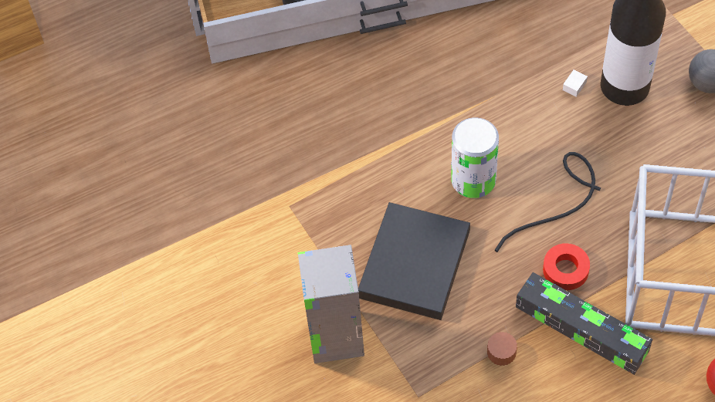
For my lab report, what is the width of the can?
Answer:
approx. 0.06 m
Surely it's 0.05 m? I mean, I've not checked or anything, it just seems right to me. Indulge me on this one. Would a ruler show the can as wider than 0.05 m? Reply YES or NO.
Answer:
YES
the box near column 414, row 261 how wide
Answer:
approx. 0.12 m
